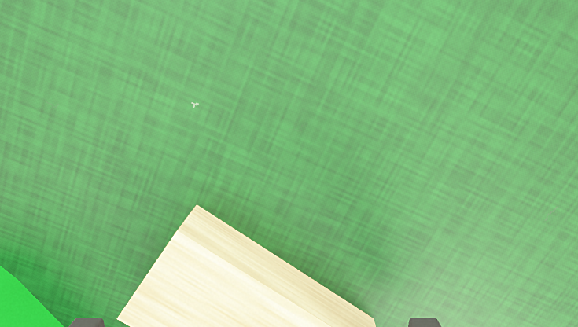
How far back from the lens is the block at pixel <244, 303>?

about 11.3 centimetres

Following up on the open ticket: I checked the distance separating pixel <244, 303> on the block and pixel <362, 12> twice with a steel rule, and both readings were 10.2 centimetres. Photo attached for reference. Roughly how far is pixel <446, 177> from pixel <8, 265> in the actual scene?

about 17.4 centimetres

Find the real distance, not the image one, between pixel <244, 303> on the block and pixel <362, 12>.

10.2 centimetres

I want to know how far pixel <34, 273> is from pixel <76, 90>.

about 7.8 centimetres

